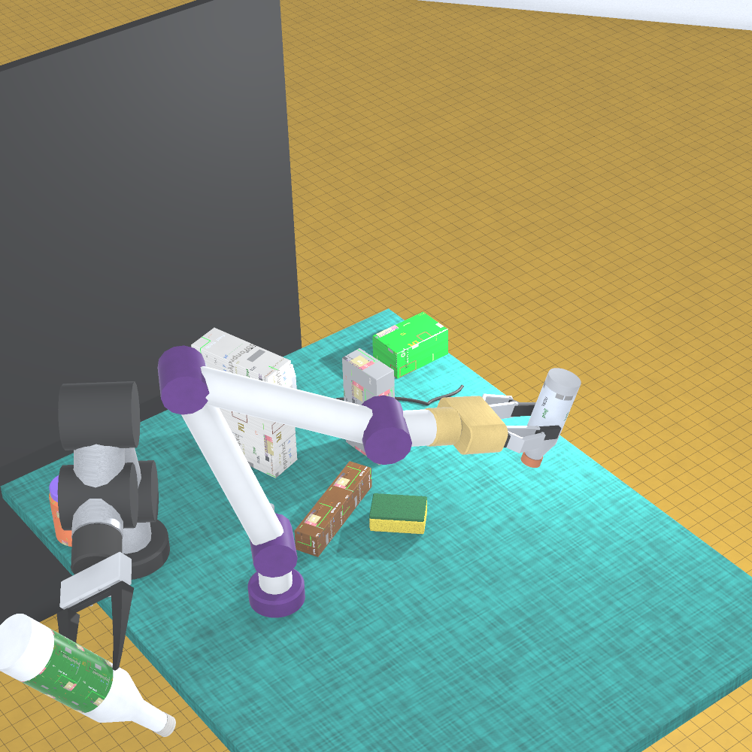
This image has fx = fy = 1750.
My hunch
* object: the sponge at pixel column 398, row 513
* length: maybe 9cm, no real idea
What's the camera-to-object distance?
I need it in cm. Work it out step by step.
Real span ≈ 8.8 cm
Endpoints: (370, 511), (426, 515)
Span in the image = √((426 − 370)² + (515 − 511)²) = 56 px
Depth = focal length × real span / span in the image = 1750 × 8.8 / 56 = 275.0 cm
